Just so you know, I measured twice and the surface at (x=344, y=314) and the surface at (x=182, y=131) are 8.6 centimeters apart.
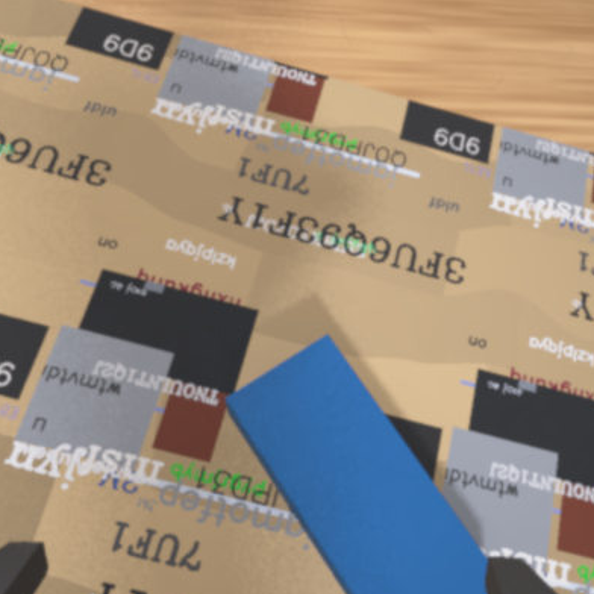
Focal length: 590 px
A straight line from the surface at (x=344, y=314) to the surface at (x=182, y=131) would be 8.6 centimeters long.
